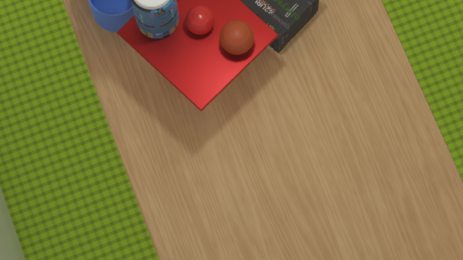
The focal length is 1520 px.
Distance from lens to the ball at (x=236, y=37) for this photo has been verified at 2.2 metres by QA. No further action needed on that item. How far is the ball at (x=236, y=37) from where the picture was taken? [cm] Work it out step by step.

Distance from the camera = 220.0 cm (your figure)
Answer: 220.0 cm
